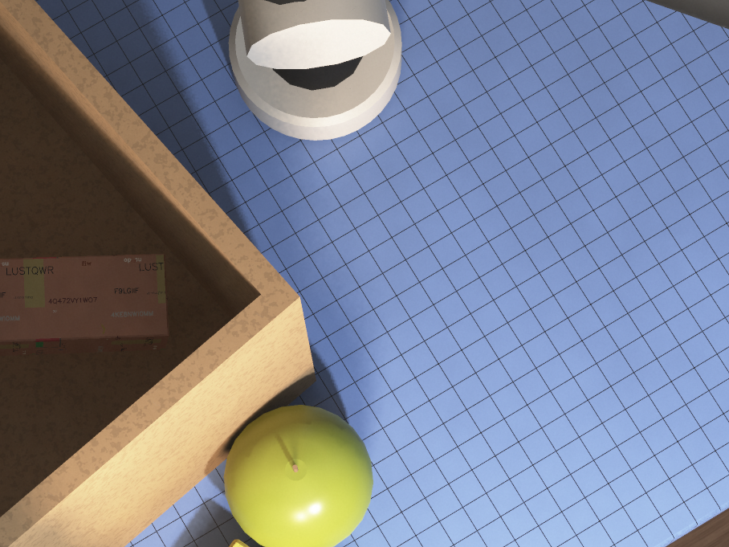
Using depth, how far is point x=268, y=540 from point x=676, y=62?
approx. 0.36 meters
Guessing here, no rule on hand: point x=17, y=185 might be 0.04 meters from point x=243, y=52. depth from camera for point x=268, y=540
approx. 1.3 meters
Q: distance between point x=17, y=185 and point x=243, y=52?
approx. 0.15 meters
